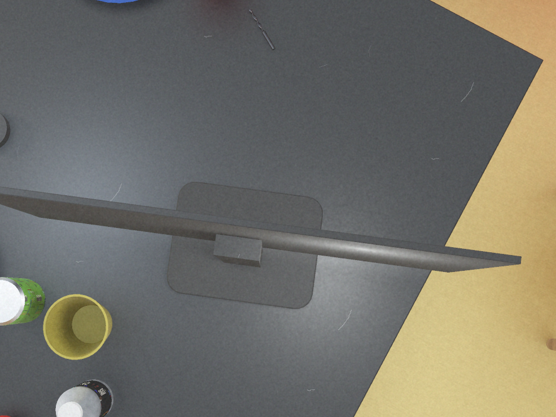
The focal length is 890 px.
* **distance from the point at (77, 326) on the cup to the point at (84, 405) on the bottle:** 6.8 inches
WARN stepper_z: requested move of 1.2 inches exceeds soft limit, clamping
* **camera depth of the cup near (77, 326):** 52.2 inches
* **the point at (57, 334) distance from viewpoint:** 49.6 inches
